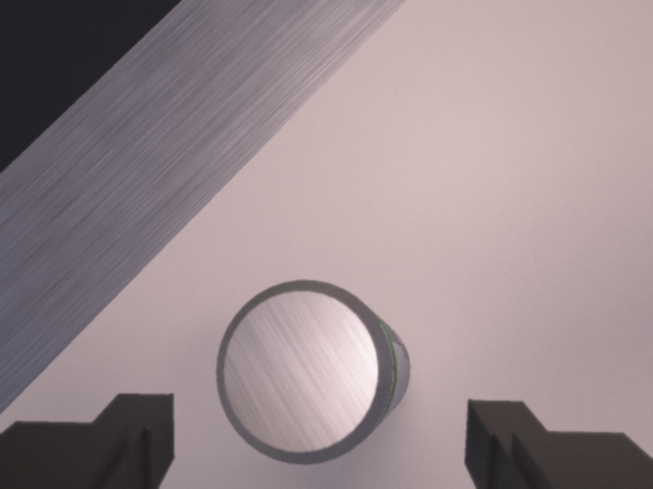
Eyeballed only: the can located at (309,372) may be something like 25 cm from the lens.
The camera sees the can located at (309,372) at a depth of 16 cm.
